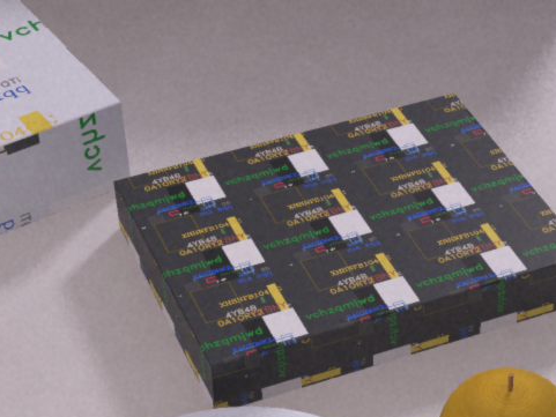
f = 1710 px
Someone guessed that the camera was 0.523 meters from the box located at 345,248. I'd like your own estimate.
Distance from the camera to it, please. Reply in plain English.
Around 0.952 meters.
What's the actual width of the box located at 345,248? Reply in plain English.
Close to 0.225 meters.
